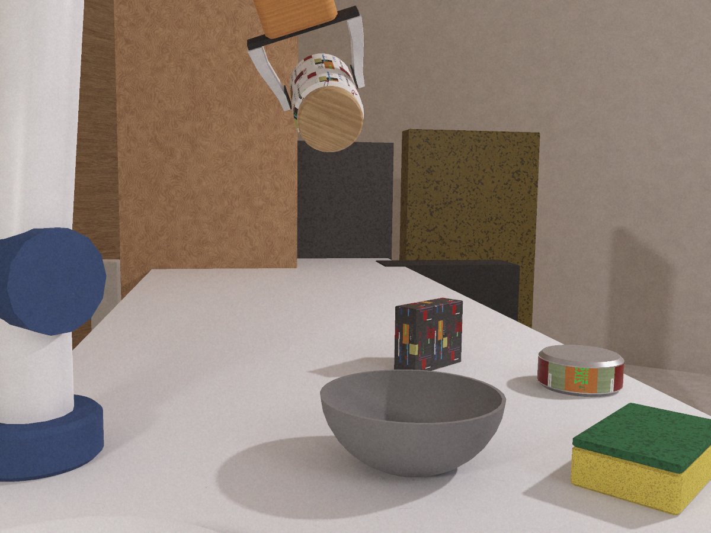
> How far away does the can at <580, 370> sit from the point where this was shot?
I'd say 69.1 cm.
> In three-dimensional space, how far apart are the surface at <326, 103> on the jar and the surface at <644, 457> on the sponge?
It comes to 44.9 cm.
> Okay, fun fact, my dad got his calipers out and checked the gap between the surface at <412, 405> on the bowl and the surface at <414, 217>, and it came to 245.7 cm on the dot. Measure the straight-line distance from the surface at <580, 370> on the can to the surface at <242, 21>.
Straight line: 126.7 cm.
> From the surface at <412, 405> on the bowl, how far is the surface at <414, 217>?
Based on your figure, 245.7 cm.
